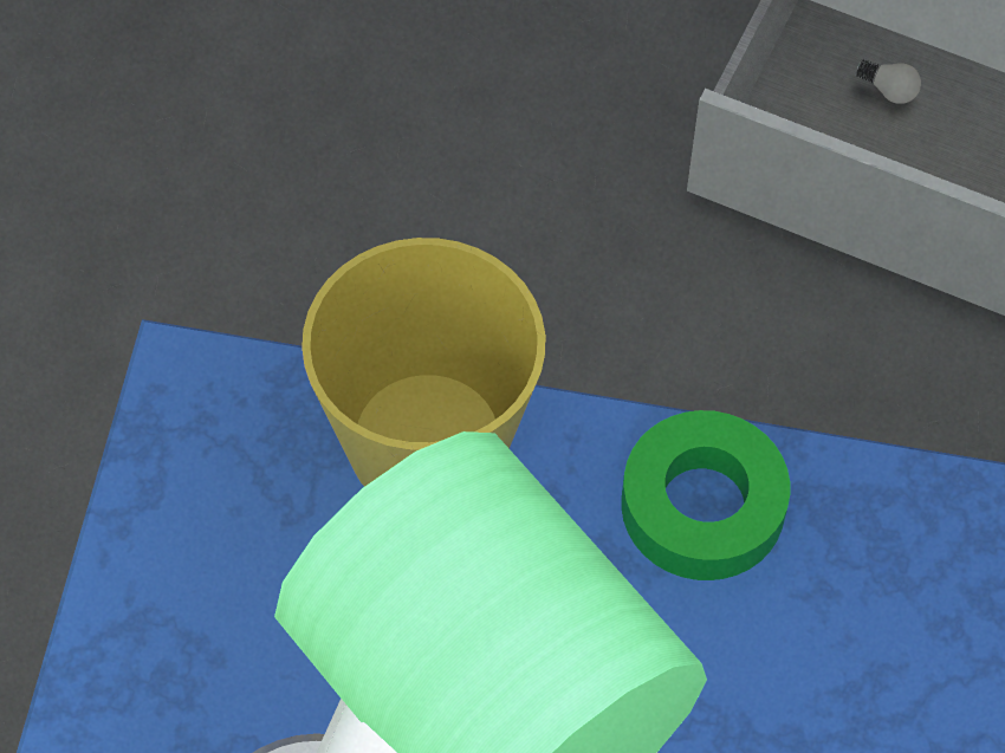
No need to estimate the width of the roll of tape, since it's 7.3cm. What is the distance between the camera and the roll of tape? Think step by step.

Actual span = 7.3 cm (your figure)
Edges: (623, 479), (785, 511)
Span in the image = √((785 - 623)² + (511 - 479)²) = 165 px
Focal length ≈ 2540 px
Distance = focal length × actual span / span in the image = 2540 × 7.3 / 165 = 112.4 cm
